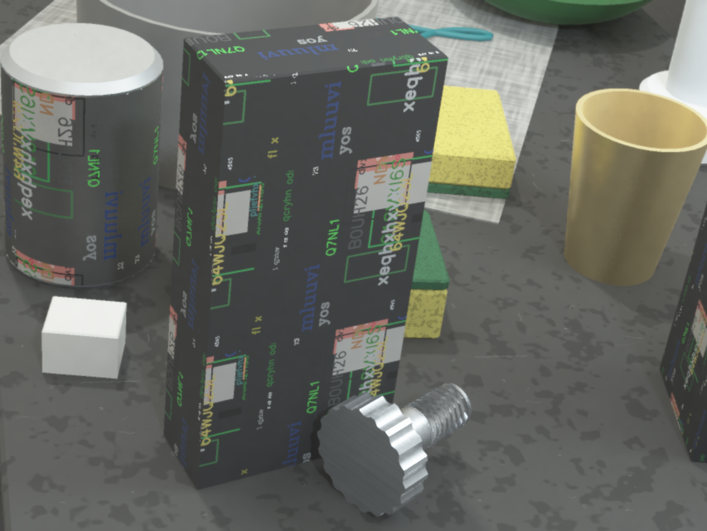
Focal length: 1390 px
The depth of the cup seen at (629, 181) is 0.693 metres.
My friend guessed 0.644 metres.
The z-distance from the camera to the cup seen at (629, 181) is 0.693 metres.
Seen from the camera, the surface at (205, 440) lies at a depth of 0.552 metres.
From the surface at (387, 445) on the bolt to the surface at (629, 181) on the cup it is 0.227 metres.
